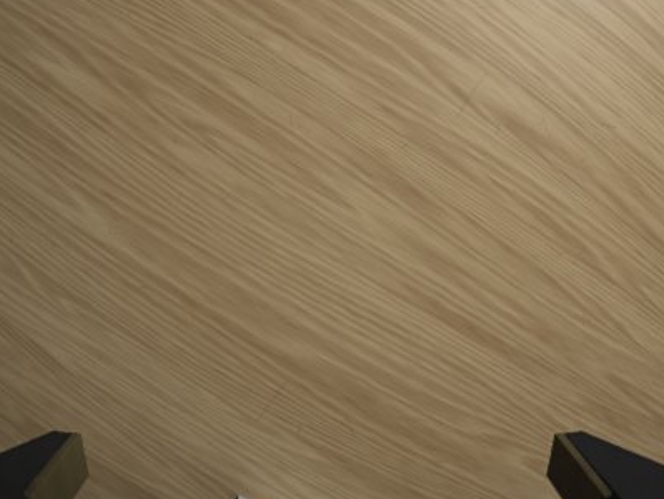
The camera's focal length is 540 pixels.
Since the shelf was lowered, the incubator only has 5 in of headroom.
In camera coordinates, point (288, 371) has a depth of 9 in.
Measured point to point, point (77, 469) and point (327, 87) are 7 in apart.
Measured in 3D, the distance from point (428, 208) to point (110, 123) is 5 in.
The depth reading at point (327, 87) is 8 in.
